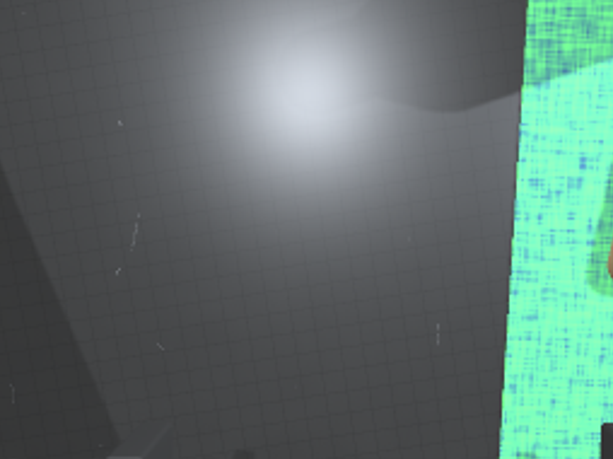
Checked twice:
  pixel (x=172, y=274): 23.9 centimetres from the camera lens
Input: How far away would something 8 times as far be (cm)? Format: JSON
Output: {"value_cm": 191.2}
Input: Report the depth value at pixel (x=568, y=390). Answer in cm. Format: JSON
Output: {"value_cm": 22.7}
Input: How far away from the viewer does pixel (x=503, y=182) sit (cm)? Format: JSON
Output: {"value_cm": 23}
